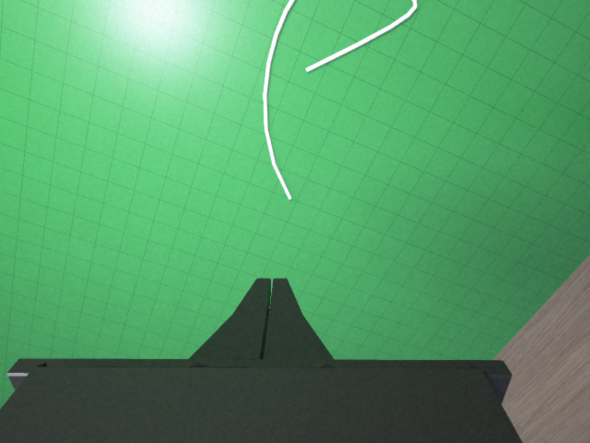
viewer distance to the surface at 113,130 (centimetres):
36.1
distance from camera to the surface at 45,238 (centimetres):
41.5
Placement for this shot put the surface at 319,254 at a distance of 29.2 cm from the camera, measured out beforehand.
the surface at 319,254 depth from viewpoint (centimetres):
29.2
